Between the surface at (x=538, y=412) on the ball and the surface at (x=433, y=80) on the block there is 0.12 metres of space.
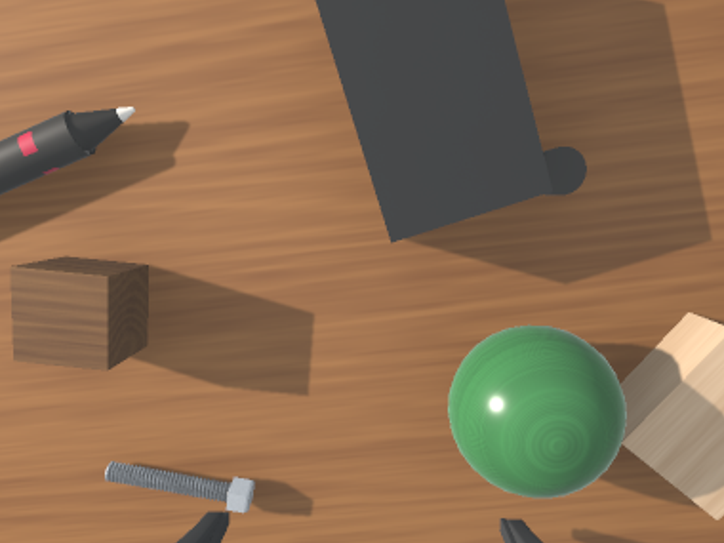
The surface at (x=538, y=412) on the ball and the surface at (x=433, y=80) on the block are 0.12 metres apart.
